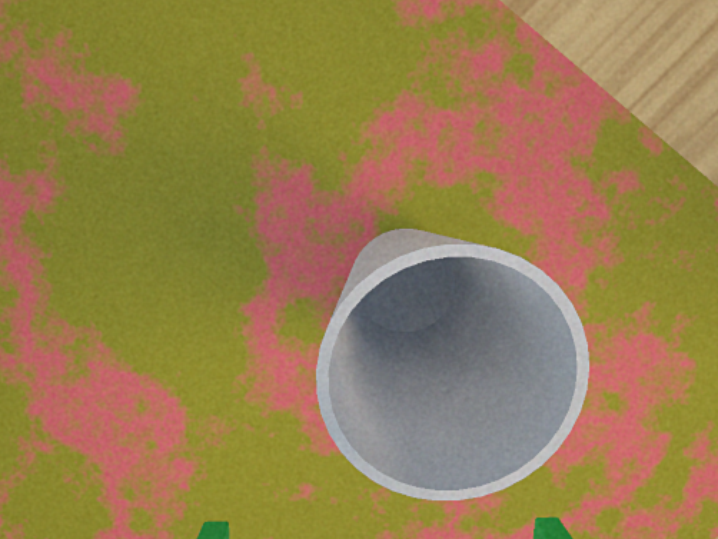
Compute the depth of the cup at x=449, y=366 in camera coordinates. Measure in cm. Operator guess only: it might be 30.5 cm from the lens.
20.5 cm

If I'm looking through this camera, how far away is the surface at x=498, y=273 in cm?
16.9 cm

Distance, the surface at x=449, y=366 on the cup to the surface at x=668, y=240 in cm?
11.8 cm

